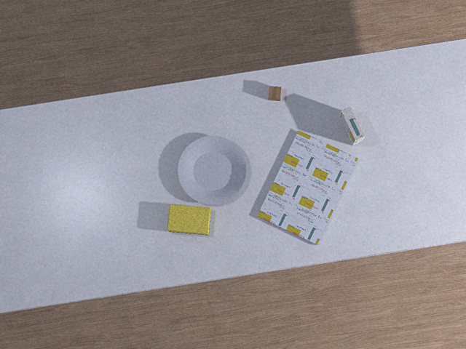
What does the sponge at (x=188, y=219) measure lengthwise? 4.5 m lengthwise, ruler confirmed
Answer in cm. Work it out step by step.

4.5 m can't be right, so I'll go by the picture.
Depth ~ 247.8 cm
Edge pixels: (168, 217), (209, 221)
Size in pixels = sqrt((209 - 168)**2 + (221 - 217)**2) = 41 px
Focal length ~ 1000 px
True size = depth * size in pixels / focal length = 247.8 * 41 / 1000 = 10.2 cm
